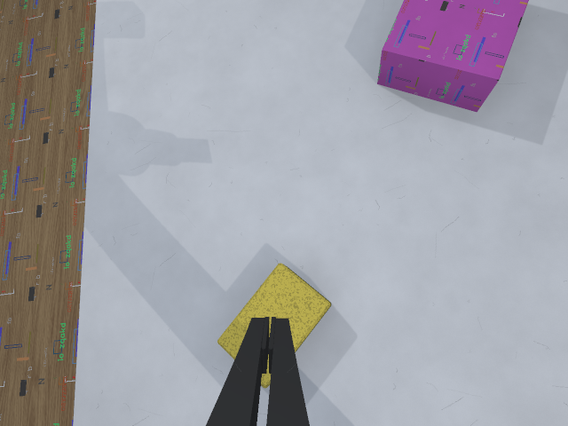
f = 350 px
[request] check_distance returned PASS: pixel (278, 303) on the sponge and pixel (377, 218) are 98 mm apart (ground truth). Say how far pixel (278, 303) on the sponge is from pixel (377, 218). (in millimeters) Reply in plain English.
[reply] I'll go with the given 98 mm.
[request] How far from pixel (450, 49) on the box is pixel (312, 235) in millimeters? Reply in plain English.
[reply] 163 mm
